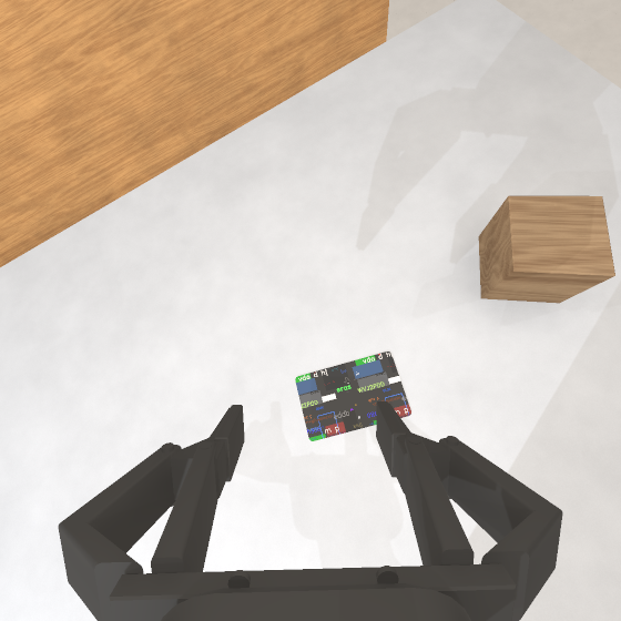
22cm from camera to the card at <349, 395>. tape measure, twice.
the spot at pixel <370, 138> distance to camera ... 28.2cm.
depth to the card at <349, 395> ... 22cm.
